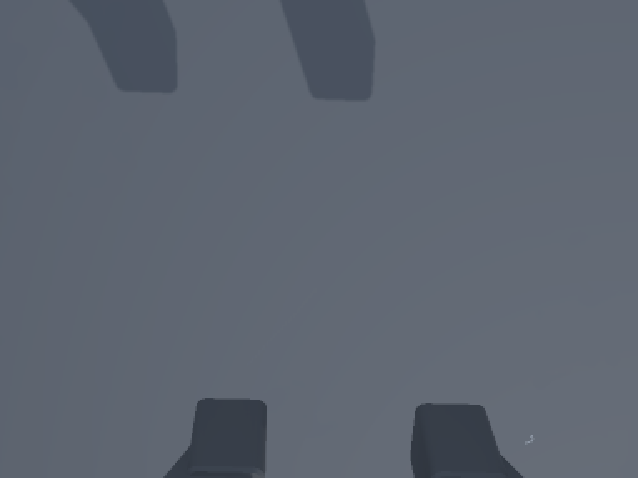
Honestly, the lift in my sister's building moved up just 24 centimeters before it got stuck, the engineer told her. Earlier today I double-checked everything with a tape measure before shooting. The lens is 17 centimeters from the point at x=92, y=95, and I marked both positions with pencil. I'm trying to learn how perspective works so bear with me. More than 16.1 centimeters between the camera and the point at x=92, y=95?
Yes
